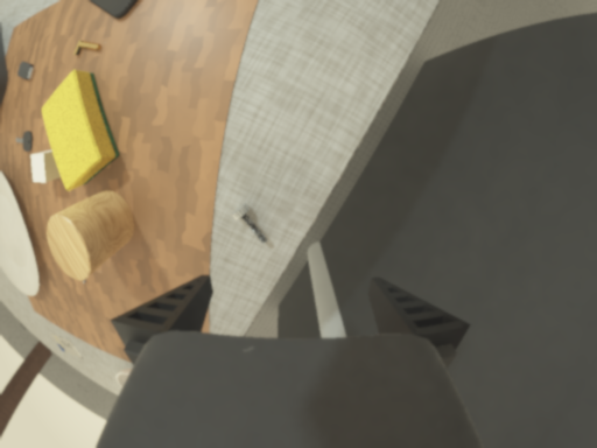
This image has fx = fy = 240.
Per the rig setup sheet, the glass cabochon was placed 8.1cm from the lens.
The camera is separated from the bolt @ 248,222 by 18.3cm.
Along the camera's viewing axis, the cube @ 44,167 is 13cm out.
